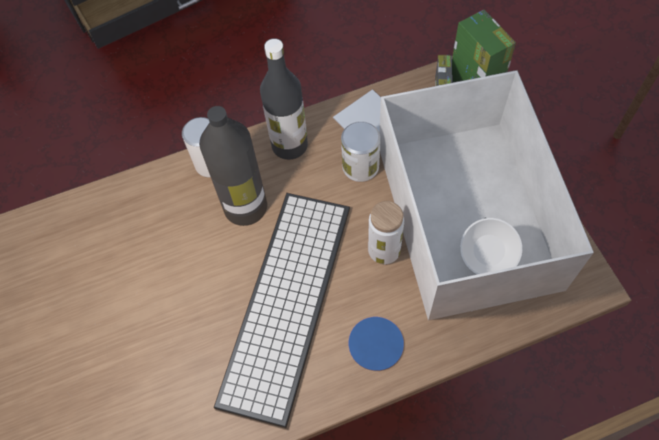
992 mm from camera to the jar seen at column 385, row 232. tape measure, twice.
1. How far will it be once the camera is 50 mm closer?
942 mm.
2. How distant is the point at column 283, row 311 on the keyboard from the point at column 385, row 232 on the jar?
202 mm.
